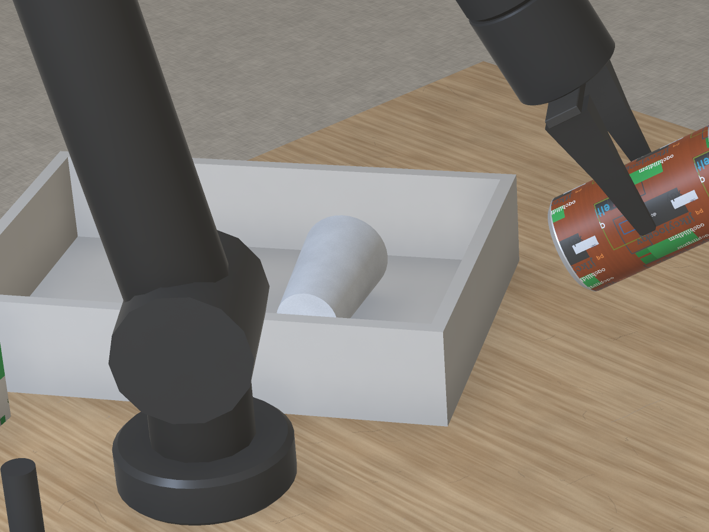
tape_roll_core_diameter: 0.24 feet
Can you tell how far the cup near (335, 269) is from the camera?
~5.8 feet
